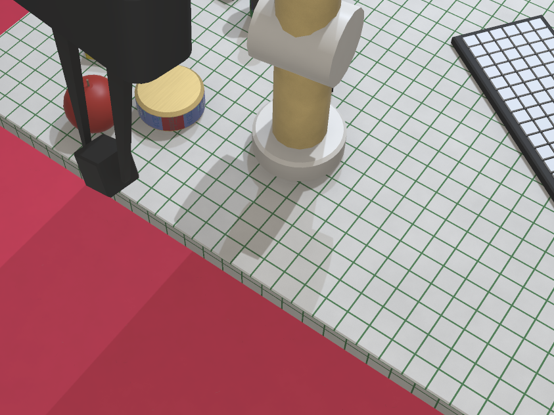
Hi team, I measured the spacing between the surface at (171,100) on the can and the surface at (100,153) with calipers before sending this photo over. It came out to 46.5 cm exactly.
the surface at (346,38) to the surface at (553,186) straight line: 31.6 cm
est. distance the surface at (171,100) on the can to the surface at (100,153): 46.5 cm
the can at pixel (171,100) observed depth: 99.1 cm
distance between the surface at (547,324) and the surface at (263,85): 44.3 cm
